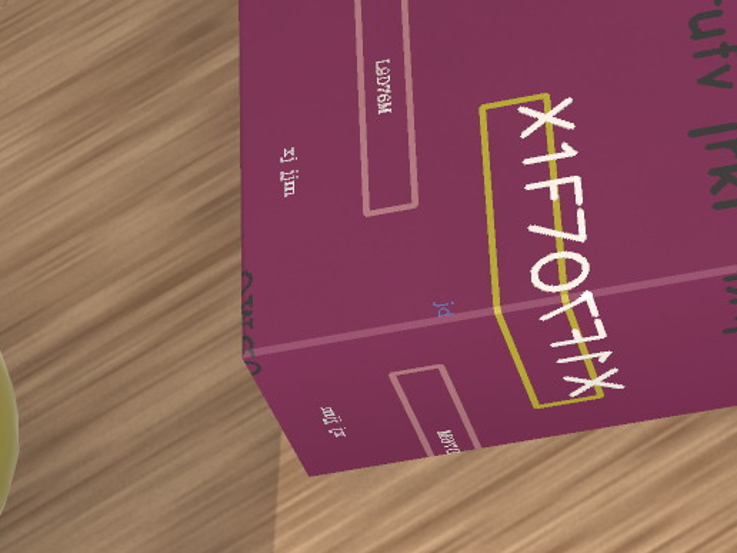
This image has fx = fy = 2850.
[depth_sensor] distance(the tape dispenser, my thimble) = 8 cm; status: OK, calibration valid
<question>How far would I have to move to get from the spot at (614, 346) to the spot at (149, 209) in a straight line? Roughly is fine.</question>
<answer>Around 10 cm.</answer>
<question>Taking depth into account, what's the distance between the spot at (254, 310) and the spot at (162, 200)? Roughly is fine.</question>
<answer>Around 7 cm.</answer>
